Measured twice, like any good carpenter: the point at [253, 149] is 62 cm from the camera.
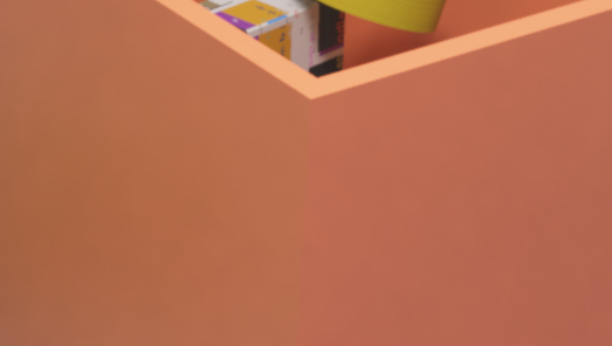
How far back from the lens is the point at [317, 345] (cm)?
Approximately 63.7 cm.

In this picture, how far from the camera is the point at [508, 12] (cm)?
Approximately 84.6 cm.

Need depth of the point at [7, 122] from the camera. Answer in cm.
Approximately 76.5 cm.

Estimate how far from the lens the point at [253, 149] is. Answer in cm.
62 cm.

